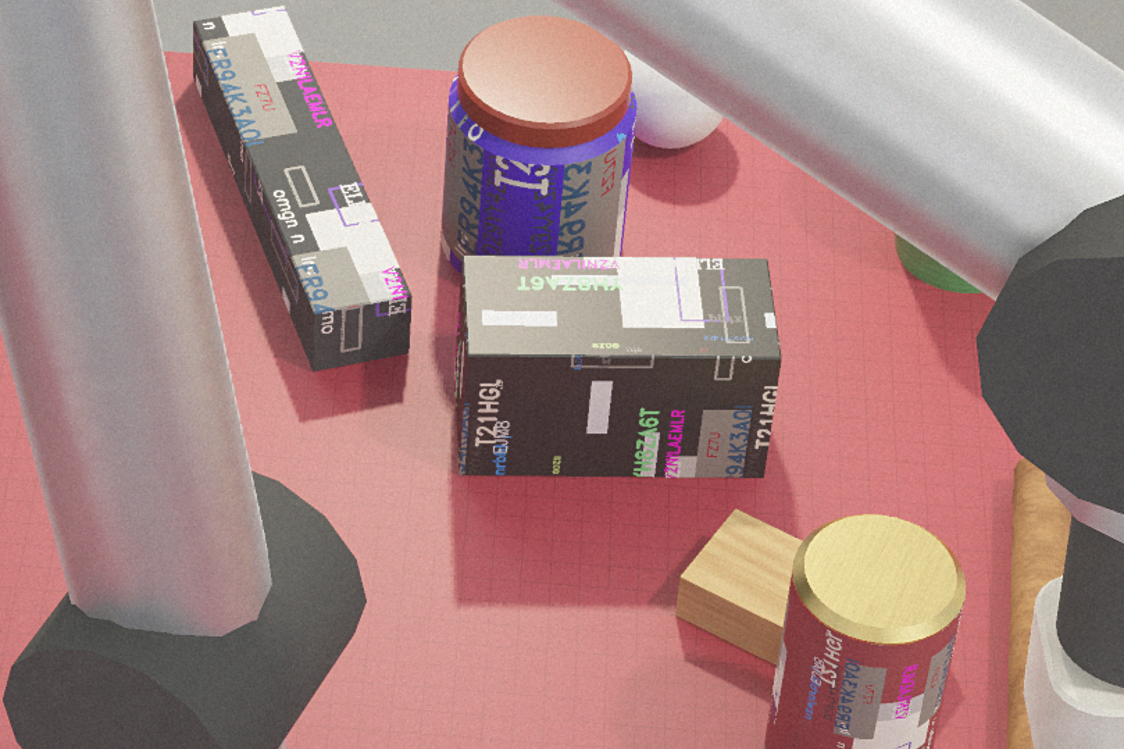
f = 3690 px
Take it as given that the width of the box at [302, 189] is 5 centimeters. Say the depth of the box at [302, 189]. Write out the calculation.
True size = 5.0 cm (from the question)
Edge pixels: (248, 209), (353, 166)
Apparent size = √((353 − 248)² + (209 − 166)²) = 113 px
Depth = focal length × true size / apparent size = 3690 × 5.0 / 113 = 163.3 cm
